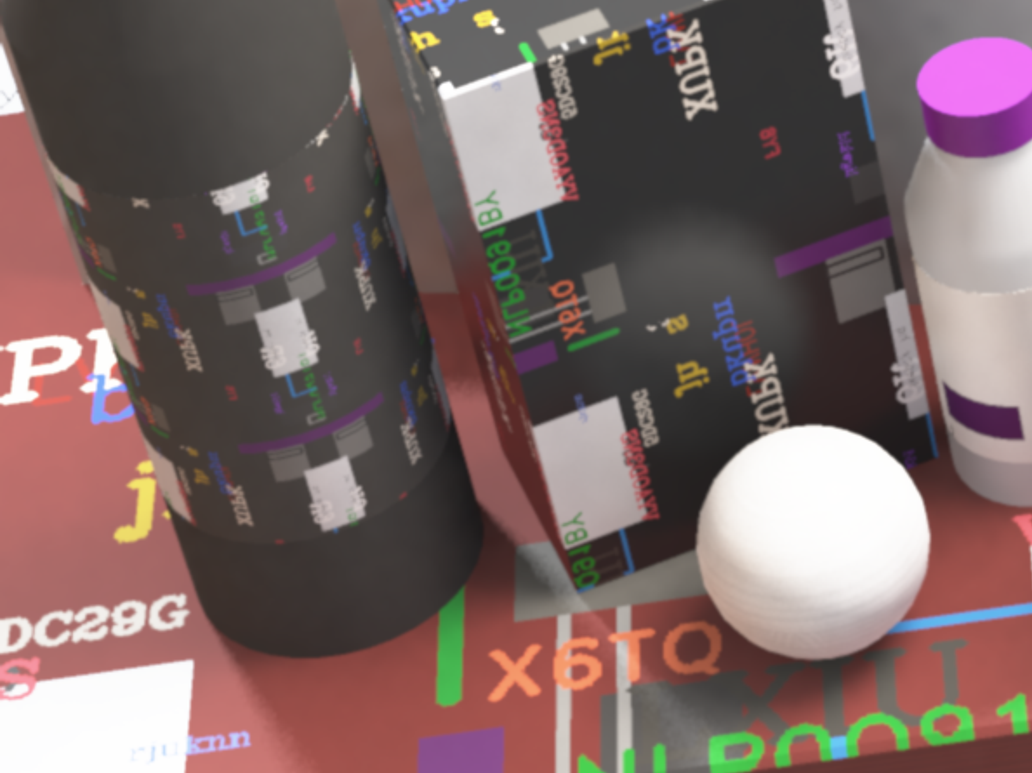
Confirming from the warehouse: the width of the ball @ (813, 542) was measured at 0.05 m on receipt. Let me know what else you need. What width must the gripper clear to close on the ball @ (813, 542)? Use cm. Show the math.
True size ~ 5.0 cm (your figure)
There's nothing to calculate: the width is 5.0 cm.
